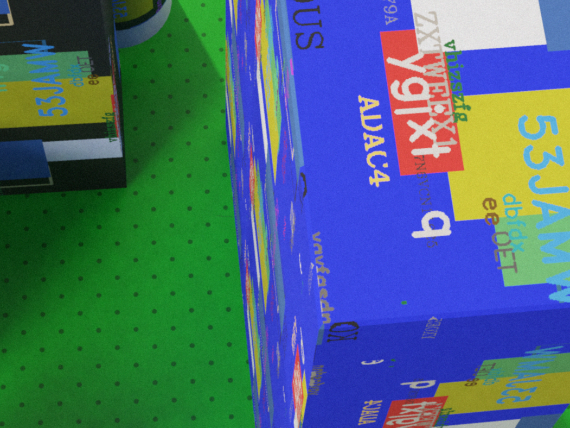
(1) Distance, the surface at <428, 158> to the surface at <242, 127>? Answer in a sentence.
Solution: Taking depth into account, the surface at <428, 158> and the surface at <242, 127> are 21.1 cm apart.
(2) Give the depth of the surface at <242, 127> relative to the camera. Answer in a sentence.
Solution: The distance between the lens and the surface at <242, 127> is 50.4 cm.
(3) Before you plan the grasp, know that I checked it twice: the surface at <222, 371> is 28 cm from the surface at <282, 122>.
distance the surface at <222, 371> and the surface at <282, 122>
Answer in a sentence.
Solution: Between the surface at <222, 371> and the surface at <282, 122>, the distance is 28 cm.
